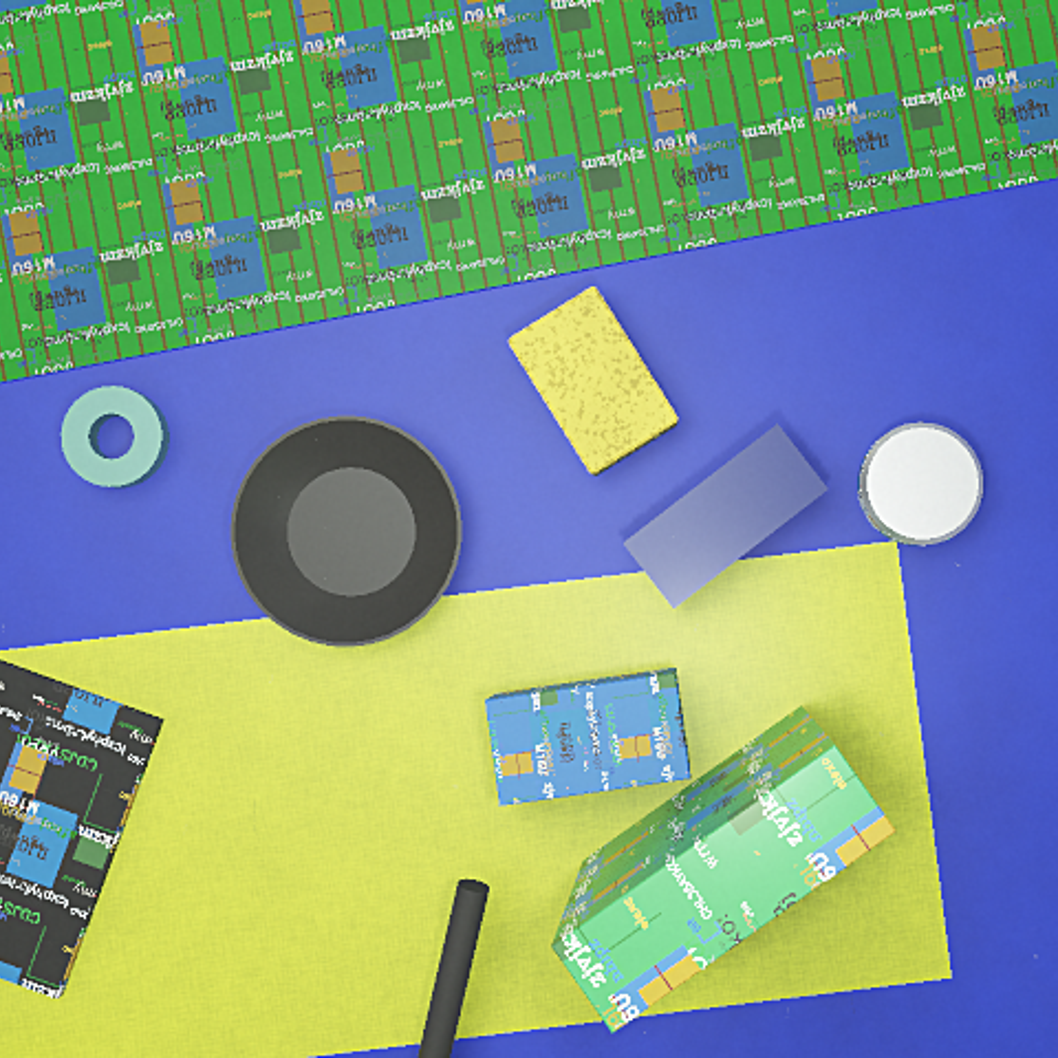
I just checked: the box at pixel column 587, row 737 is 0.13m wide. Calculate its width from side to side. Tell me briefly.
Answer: 0.13m
